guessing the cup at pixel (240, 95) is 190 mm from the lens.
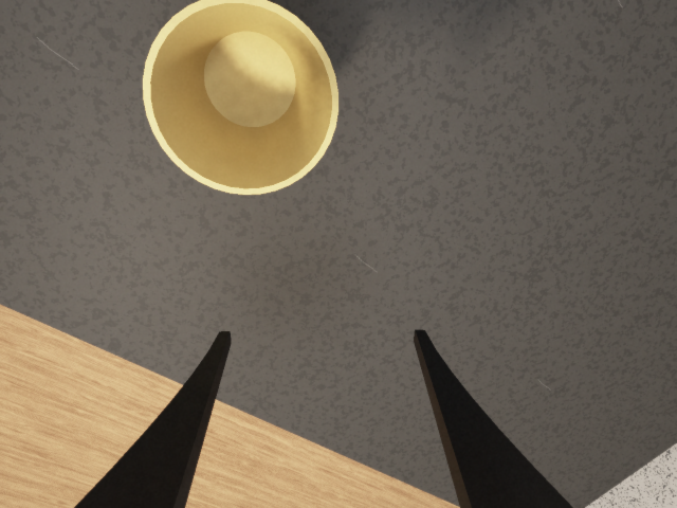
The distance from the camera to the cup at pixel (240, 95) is 265 mm.
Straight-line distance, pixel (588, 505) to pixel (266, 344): 460 mm.
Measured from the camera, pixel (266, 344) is 359 mm away.
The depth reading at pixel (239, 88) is 264 mm.
